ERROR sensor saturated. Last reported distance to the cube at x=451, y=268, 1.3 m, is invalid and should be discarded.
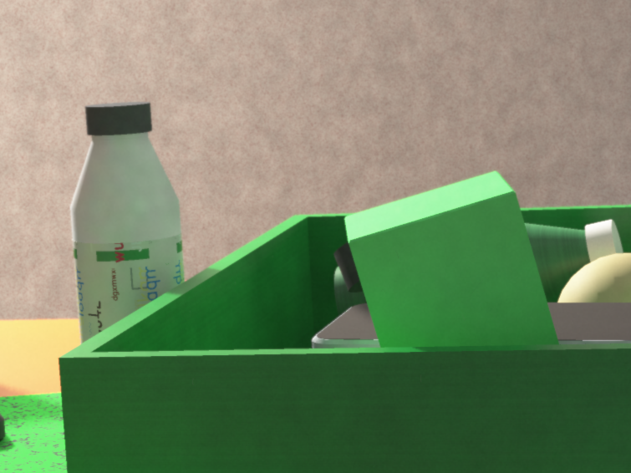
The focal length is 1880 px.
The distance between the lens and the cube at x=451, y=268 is 0.67 m.
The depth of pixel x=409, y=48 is 4.93 m.
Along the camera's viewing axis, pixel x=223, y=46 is 4.56 m out.
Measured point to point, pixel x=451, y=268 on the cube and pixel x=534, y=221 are 0.35 m apart.
